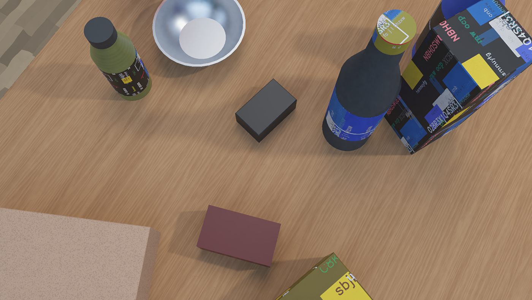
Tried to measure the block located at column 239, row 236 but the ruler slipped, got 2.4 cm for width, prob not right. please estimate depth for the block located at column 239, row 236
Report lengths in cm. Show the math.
Actual size: about 4.8 cm
Opposite edges: (232, 257), (244, 214)
Size in pixels = sqrt((244 - 232)^2 + (257 - 214)^2) = 45 px
Focal length: about 460 px
Depth = focal length * actual size / size in pixels = 460 * 4.8 / 45 = 49.1 cm
